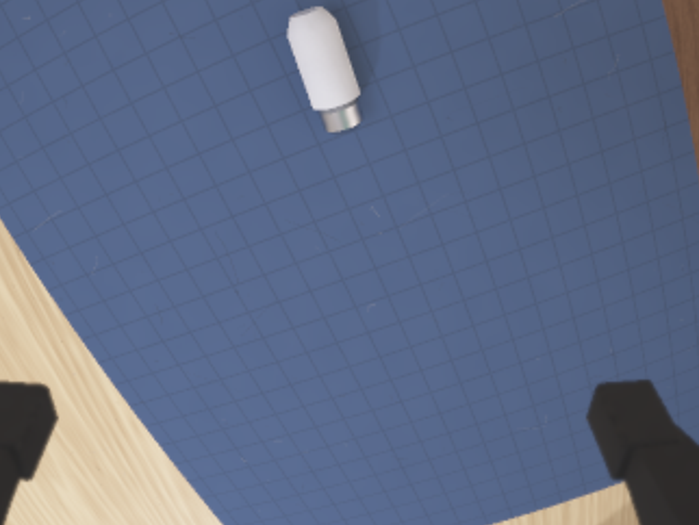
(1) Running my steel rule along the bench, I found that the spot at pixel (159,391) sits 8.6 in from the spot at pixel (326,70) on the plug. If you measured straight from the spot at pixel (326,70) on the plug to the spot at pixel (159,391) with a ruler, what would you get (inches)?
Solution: 8.6 in
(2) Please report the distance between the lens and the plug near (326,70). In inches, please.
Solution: 10.7 in
